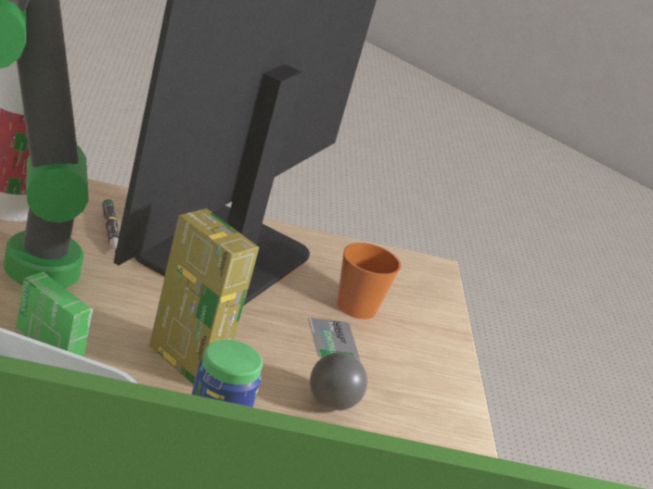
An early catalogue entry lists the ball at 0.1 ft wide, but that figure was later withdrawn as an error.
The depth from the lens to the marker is 5.4 ft.
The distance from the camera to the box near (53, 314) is 4.5 ft.
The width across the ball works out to 0.2 ft.
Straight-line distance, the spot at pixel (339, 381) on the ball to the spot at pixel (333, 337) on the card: 0.6 ft.
